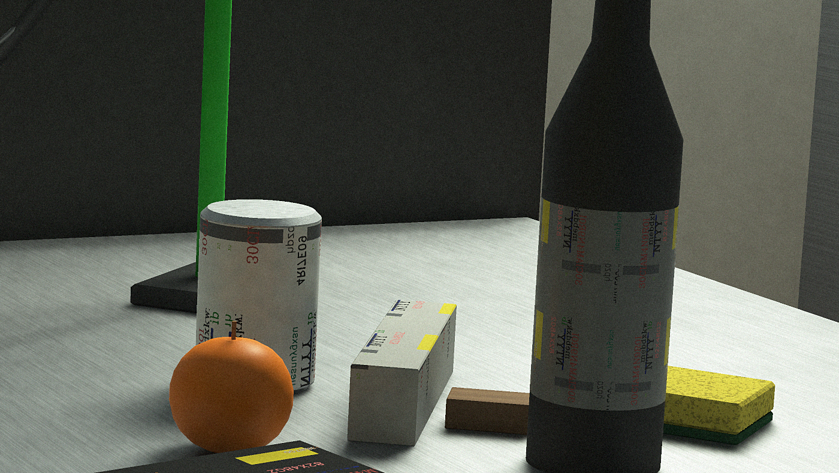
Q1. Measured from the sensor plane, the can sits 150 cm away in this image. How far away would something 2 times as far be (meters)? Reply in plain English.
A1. That comes to 3 meters.

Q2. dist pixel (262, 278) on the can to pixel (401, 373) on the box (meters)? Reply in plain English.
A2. It comes to 0.13 meters.

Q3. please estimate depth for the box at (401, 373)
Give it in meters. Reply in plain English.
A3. The depth is 1.42 meters.

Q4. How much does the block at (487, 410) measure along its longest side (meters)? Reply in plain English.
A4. 0.05 meters end to end.

